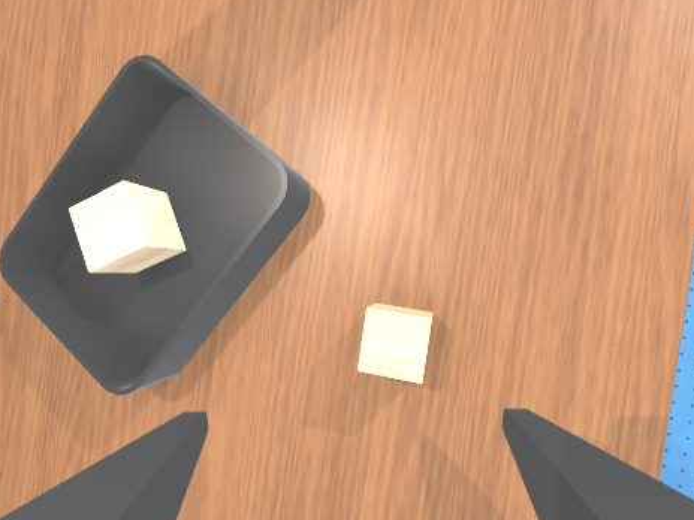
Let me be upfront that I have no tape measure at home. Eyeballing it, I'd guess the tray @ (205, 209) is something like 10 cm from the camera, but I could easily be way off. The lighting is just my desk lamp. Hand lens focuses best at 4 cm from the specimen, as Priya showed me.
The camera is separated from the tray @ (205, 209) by 28 cm.
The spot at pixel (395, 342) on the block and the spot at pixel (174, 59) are 25 cm apart.
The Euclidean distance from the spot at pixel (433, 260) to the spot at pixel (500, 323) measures 5 cm.
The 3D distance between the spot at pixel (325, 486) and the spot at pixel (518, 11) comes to 31 cm.
